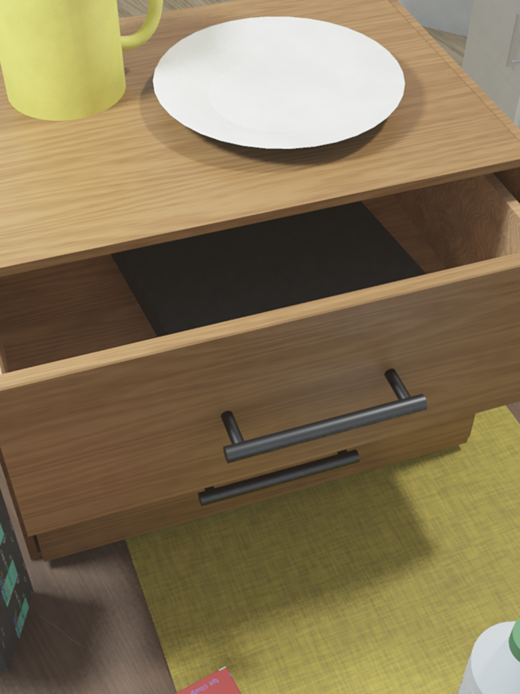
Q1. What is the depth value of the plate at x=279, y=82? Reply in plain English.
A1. The z-distance from the camera to the plate at x=279, y=82 is 71.9cm.

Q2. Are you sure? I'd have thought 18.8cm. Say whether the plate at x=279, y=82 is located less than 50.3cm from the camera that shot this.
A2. no

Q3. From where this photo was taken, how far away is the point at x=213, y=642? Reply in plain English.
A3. The z-distance from the camera to the point at x=213, y=642 is 74.3cm.

